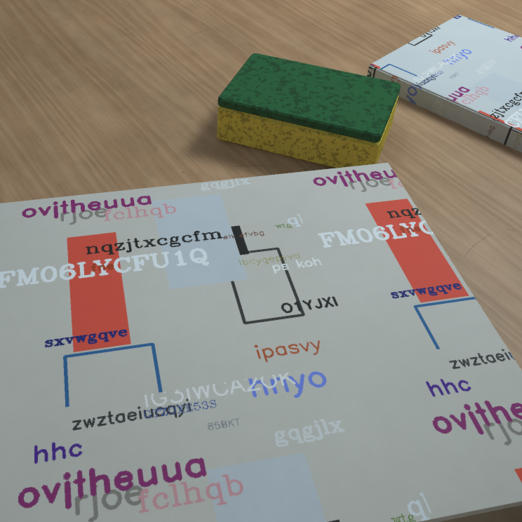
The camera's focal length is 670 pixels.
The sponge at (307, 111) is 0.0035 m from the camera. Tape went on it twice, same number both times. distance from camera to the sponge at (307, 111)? That 0.0035 m doesn't fit this picture. I'd estimate 0.4 m.
